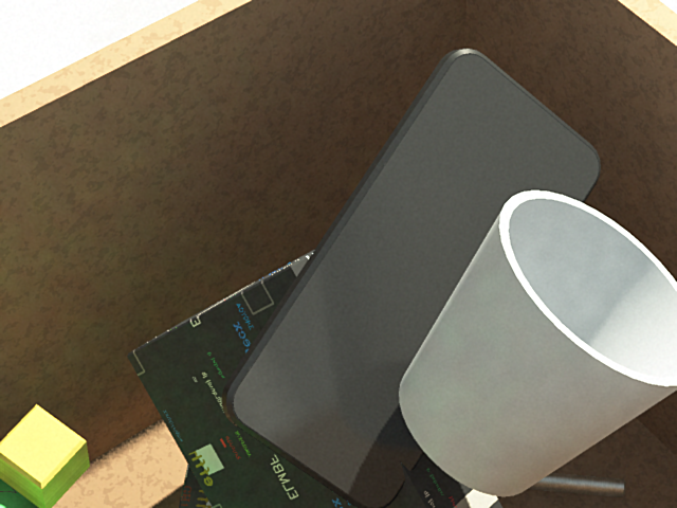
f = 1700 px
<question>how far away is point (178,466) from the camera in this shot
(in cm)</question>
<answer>75.7 cm</answer>
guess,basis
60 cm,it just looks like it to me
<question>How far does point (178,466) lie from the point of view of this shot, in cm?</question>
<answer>75.7 cm</answer>
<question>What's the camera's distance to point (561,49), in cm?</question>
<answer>67.5 cm</answer>
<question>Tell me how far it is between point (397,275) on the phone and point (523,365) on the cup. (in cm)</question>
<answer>8.3 cm</answer>
